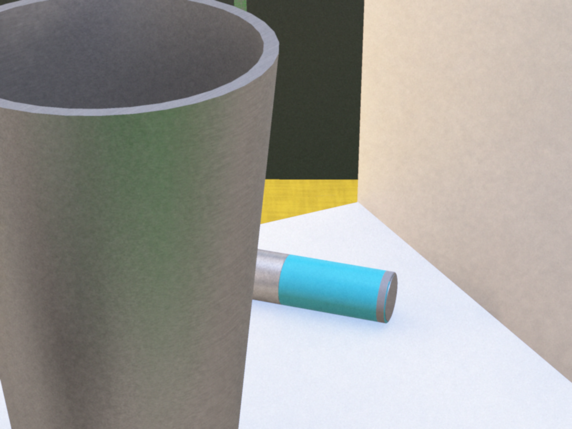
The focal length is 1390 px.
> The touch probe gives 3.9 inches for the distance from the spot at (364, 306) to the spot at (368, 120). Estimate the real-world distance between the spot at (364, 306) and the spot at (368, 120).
3.9 inches
